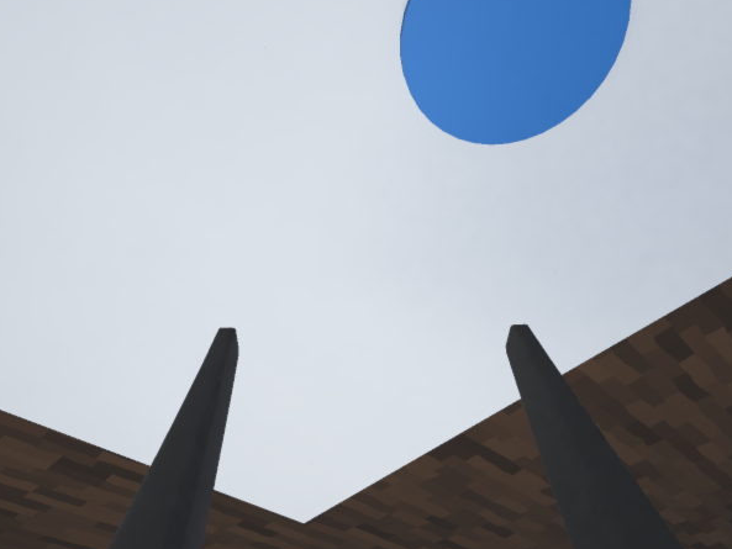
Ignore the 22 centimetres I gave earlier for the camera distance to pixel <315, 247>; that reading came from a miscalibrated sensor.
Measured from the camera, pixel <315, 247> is 27.6 centimetres away.
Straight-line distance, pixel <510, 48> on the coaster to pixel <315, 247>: 13.1 centimetres.
